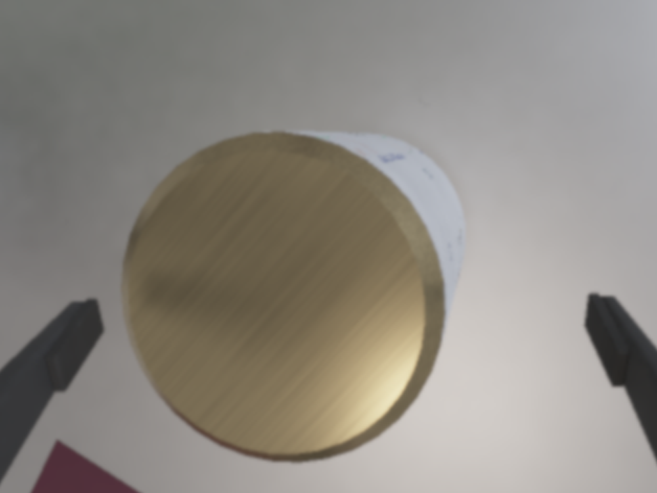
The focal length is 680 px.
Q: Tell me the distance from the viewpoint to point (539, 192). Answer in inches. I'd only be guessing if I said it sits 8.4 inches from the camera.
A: 9.3 inches.
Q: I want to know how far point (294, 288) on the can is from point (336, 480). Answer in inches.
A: 5.9 inches.
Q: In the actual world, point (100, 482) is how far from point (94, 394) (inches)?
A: 1.5 inches.
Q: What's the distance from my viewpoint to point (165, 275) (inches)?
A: 6 inches.
